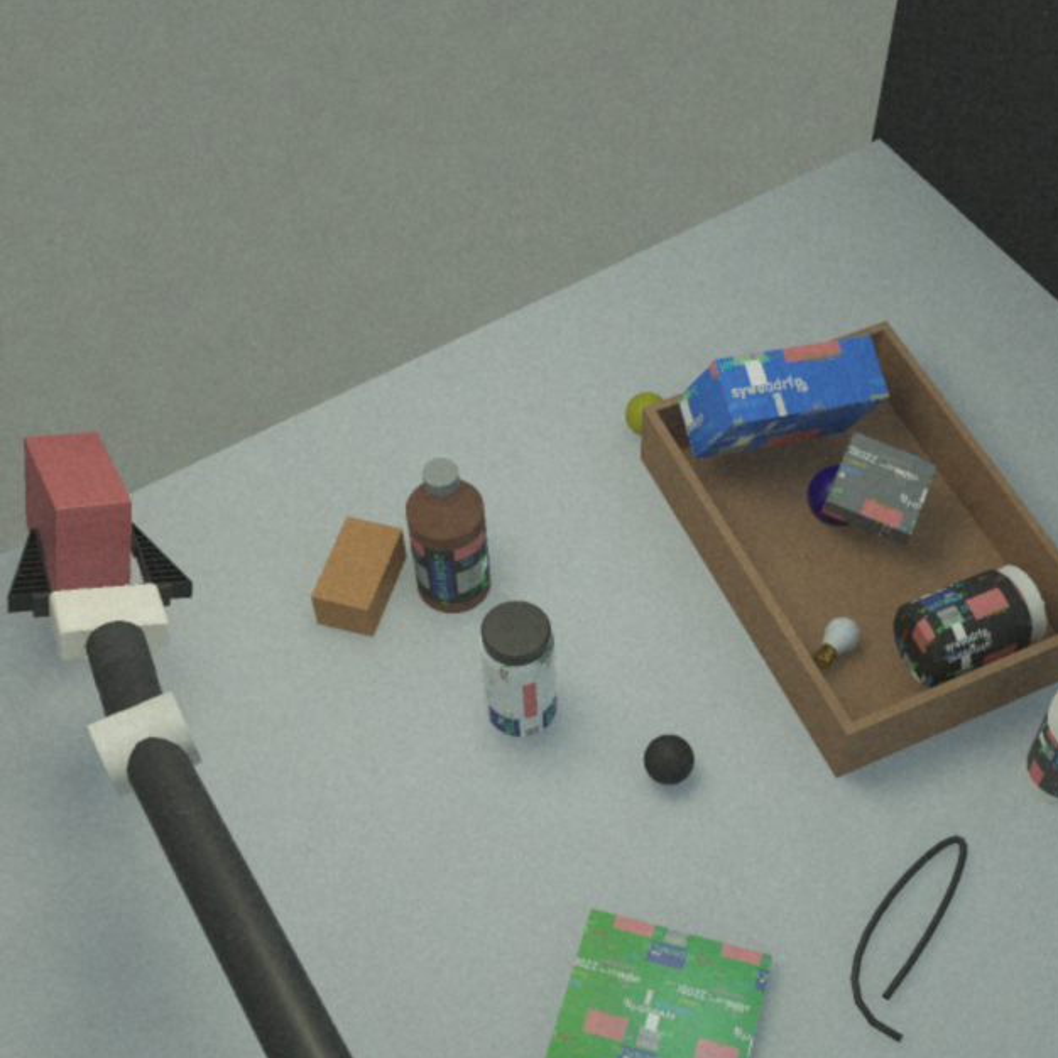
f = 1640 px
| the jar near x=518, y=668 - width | 0.06 metres |
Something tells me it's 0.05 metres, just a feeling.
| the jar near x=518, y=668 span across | 0.06 metres |
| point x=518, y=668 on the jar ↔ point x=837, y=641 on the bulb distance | 0.3 metres |
